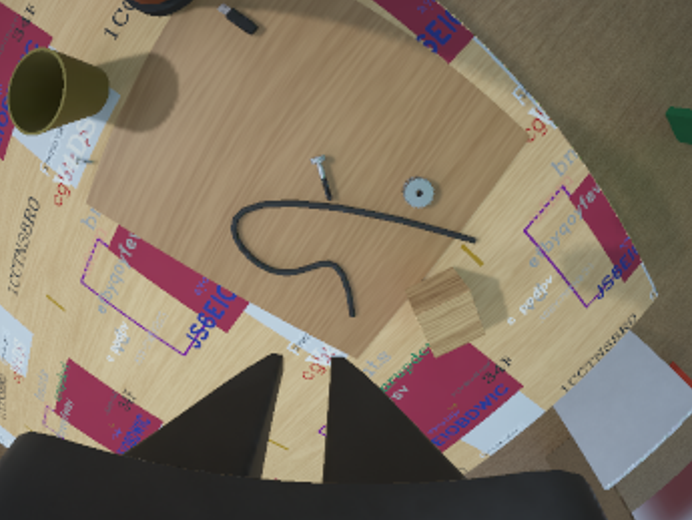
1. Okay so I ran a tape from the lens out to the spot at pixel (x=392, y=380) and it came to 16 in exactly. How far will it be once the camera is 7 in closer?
9 in.
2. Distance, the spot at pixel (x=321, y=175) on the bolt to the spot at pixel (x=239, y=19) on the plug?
Around 6.1 in.
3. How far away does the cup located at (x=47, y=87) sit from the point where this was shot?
Around 9.1 in.
